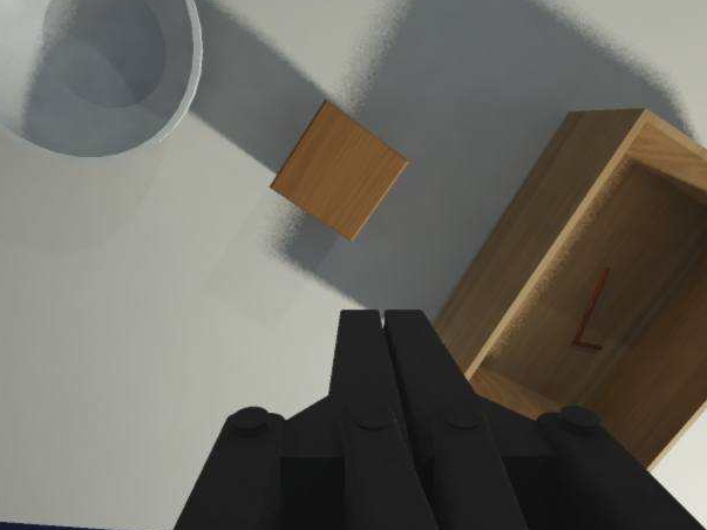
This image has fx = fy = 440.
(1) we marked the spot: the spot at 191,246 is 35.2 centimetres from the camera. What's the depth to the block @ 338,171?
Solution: 27.9 centimetres
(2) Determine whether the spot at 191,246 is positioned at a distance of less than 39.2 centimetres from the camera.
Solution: yep
